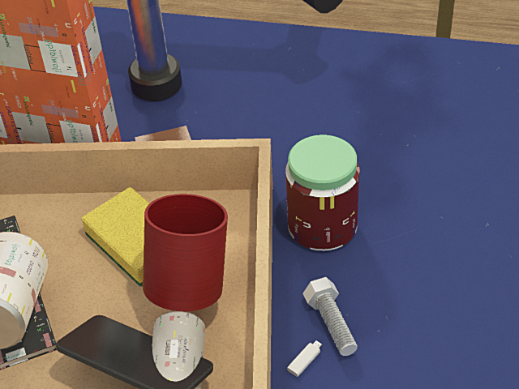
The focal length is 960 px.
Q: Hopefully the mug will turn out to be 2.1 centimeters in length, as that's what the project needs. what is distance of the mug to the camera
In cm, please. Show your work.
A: True size ≈ 12.2 cm
Opposite edges: (183, 311), (186, 194)
Size in pixels = sqrt((186 - 183)^2 + (311 - 194)^2) = 117 px
Distance from the camera = focal length * true size / size in pixels = 960 * 12.2 / 117 = 100.1 cm
